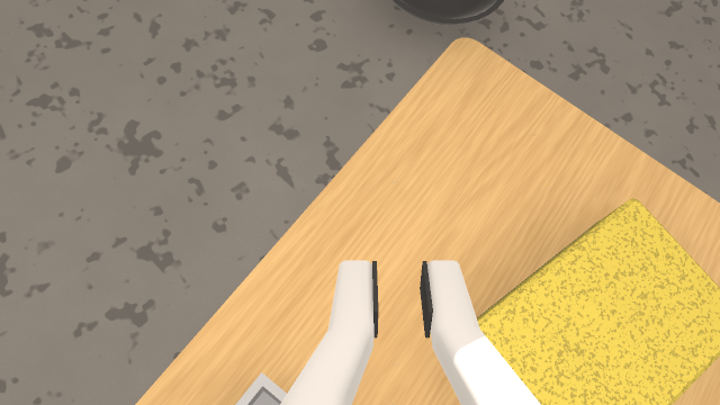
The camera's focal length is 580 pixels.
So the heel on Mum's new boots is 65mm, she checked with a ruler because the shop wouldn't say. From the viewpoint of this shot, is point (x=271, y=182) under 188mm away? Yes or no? no
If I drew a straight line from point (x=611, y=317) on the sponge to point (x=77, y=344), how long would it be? 215mm
